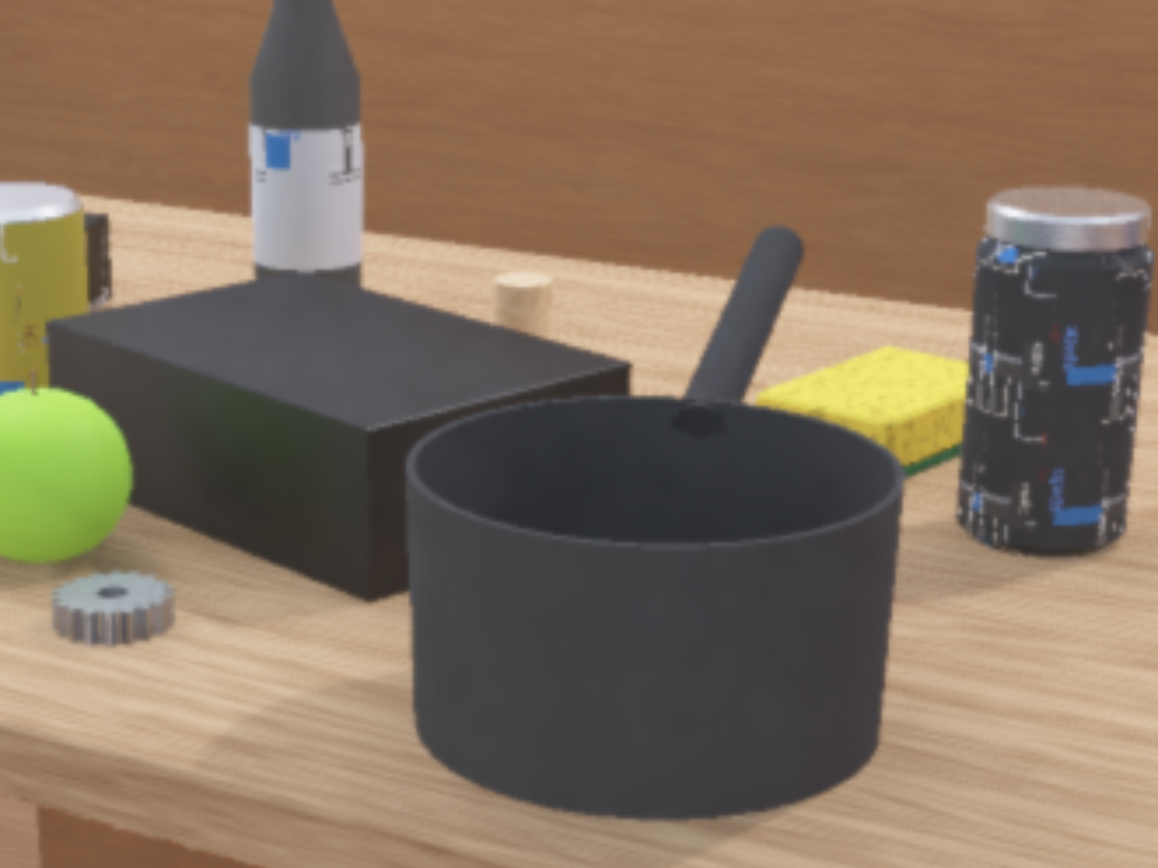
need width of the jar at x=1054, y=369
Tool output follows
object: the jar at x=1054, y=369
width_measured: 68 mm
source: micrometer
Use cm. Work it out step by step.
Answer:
Physical size ~ 6.8 cm (from the question)
Answer: 6.8 cm
